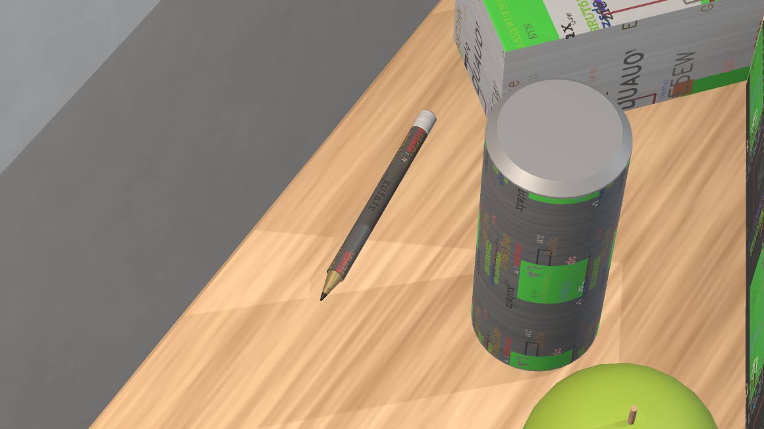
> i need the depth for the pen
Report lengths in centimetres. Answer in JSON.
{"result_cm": 83.6}
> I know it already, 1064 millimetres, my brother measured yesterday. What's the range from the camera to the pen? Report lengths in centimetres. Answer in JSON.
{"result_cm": 106.4}
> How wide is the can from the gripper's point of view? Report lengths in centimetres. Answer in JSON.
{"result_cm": 6.6}
